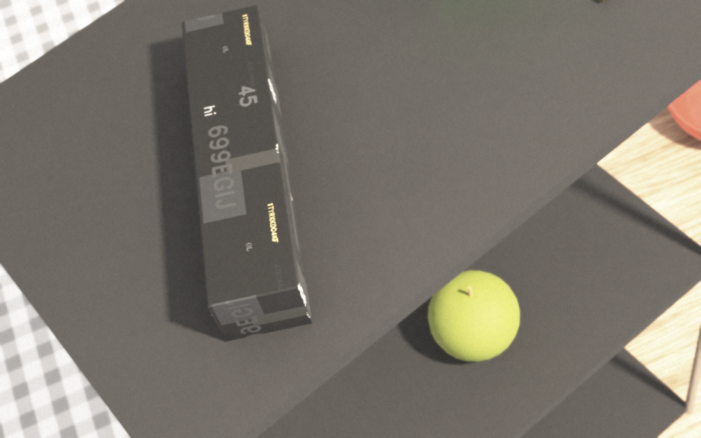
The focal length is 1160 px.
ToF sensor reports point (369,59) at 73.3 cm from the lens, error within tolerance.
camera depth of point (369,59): 73.3 cm
